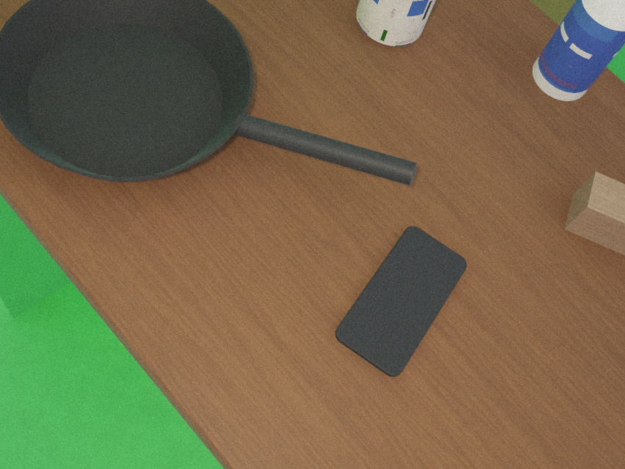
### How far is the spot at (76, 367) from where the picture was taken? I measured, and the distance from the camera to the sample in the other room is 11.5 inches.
59.3 inches

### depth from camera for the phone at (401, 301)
26.2 inches

